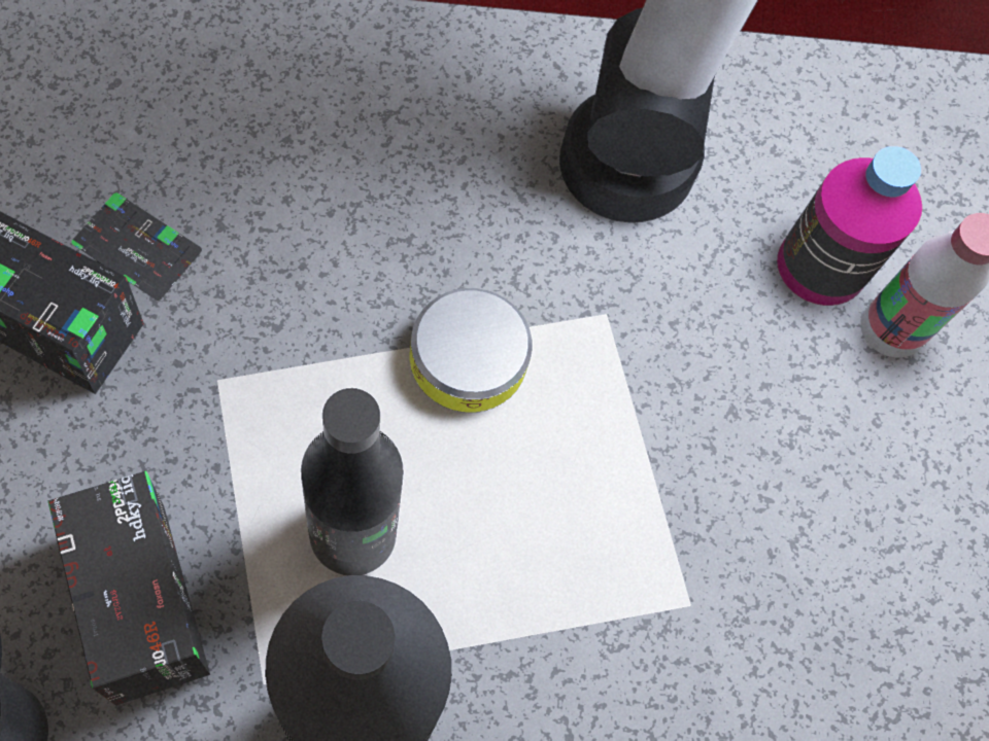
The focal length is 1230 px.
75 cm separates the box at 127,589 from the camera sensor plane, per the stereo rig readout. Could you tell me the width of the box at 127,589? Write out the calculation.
Distance from the camera = 75.0 cm (as stated)
Opposite edges: (72, 604), (181, 574)
Size in pixels = √((181 − 72)² + (604 − 574)²) = 113 px
Physical size = distance from the camera × size in pixels ÷ focal length = 75.0 × 113 ÷ 1230 = 6.9 cm
